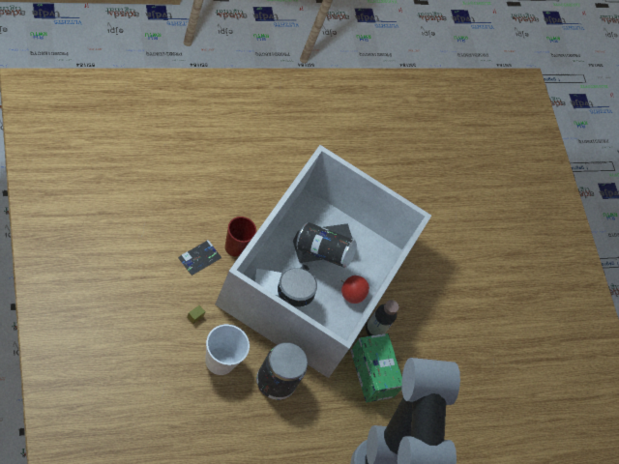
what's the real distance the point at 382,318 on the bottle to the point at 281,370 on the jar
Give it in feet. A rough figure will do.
1 ft.
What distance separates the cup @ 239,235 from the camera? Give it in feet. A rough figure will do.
9 ft.
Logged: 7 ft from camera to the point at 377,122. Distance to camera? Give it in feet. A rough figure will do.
7 ft.
